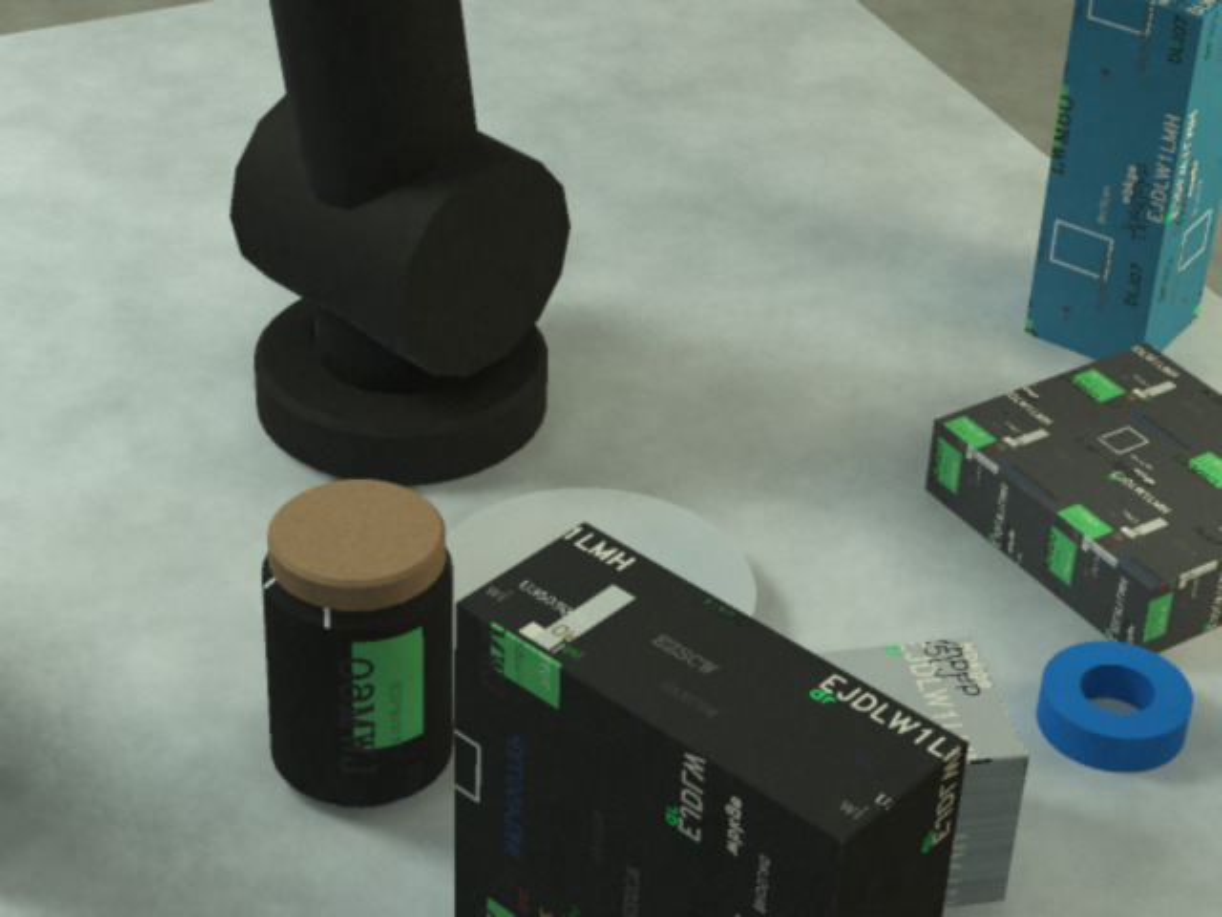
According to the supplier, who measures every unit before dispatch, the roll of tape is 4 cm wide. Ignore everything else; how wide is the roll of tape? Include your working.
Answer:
Physical size = 4.0 cm (given)
Answer: 4.0 cm
